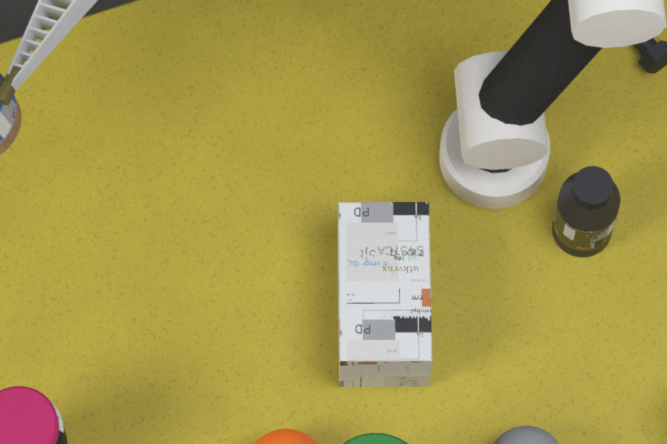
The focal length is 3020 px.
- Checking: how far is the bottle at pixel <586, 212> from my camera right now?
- 2.24 meters.
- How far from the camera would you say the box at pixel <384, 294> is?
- 2.23 meters.
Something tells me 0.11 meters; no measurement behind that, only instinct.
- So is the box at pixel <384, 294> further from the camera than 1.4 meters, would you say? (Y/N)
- Y.
